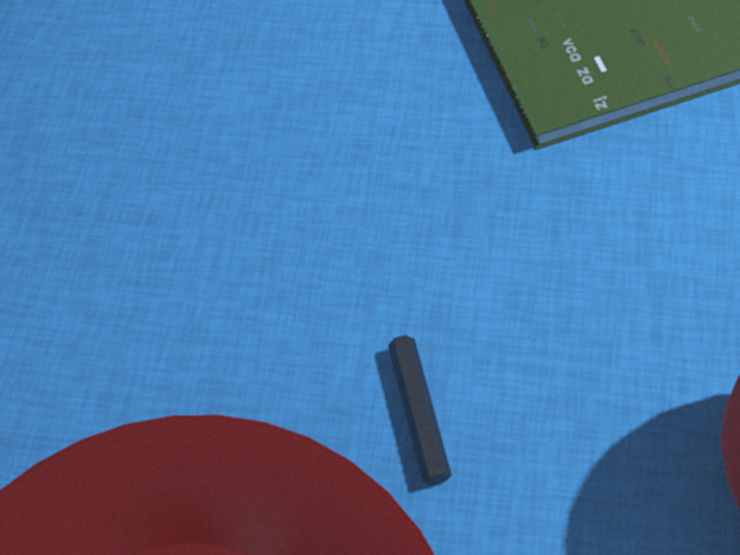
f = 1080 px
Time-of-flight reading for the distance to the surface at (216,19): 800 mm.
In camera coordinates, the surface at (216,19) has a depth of 800 mm.
